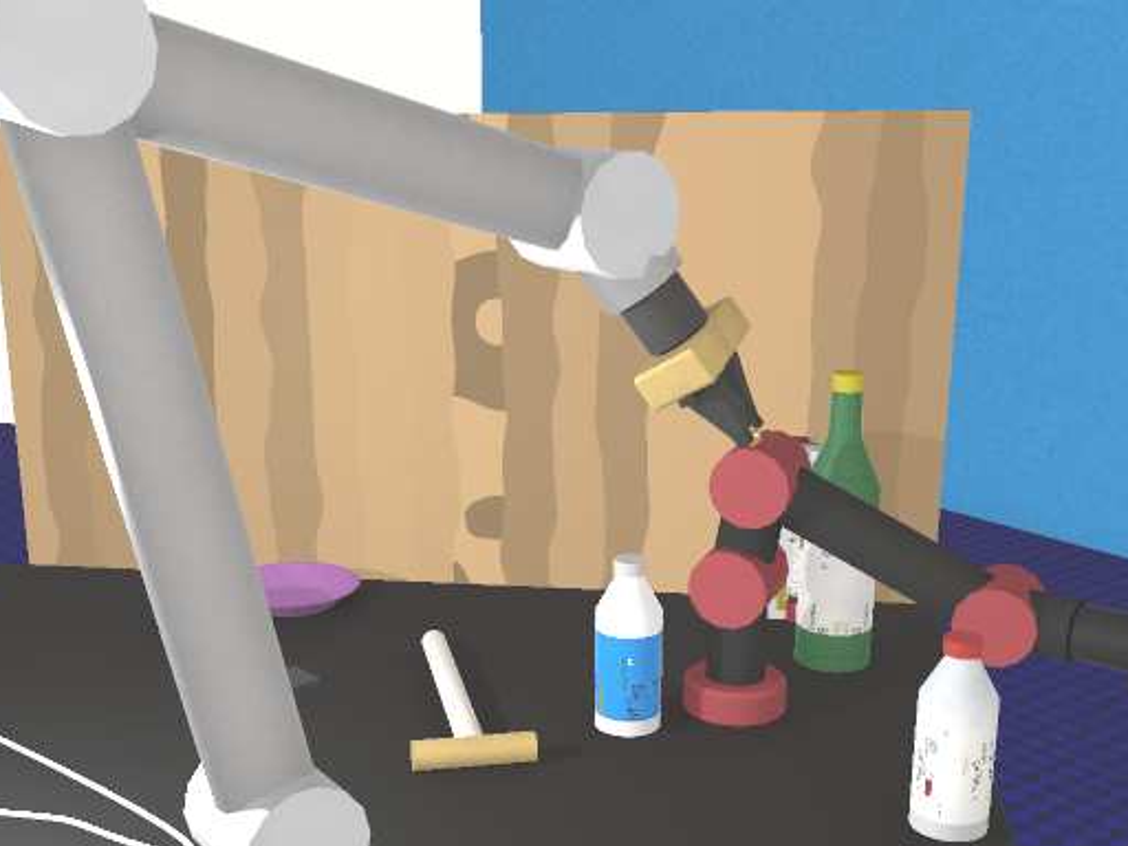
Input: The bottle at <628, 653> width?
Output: It measures about 0.06 m.
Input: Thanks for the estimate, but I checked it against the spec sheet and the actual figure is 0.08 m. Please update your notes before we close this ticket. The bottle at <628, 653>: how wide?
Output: You said it's 0.08 m.
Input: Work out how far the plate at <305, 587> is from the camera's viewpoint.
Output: The depth is 2.42 m.
